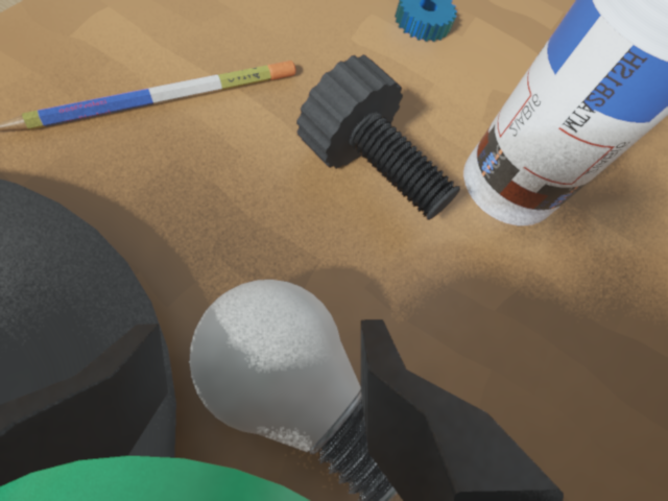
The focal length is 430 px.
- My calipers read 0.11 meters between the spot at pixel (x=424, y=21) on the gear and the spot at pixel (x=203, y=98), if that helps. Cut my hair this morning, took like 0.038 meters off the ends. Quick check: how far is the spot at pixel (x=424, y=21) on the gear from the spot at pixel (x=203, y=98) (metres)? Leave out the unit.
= 0.11
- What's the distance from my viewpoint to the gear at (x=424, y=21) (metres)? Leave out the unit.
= 0.203
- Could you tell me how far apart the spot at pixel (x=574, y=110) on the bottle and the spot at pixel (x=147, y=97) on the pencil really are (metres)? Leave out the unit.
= 0.147
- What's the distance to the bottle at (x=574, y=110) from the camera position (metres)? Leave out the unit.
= 0.122
